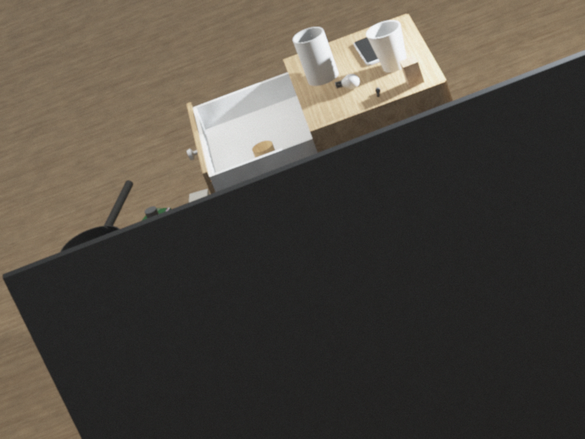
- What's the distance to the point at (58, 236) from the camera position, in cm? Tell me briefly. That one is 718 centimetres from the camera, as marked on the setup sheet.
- From what you told me, 718 centimetres.
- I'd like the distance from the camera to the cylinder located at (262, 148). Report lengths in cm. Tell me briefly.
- 466 centimetres.
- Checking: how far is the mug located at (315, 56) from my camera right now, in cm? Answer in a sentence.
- That's 466 centimetres.
